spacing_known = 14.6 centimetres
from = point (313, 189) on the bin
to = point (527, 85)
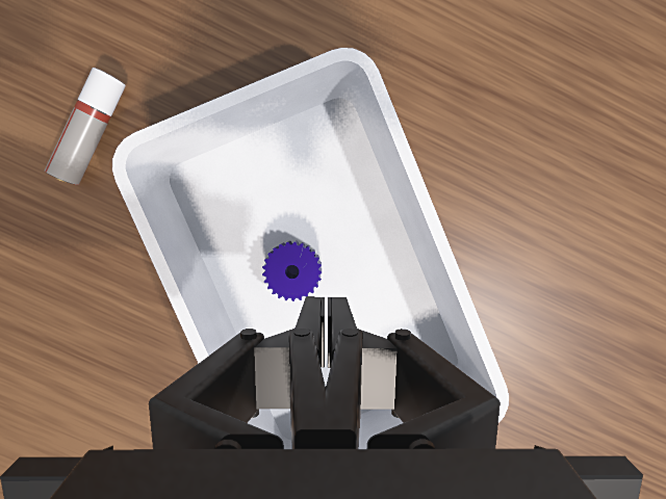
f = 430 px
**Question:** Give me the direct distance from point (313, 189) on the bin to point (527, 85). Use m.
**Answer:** 0.146 m.

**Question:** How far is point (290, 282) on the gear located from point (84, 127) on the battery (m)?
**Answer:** Approximately 0.144 m.

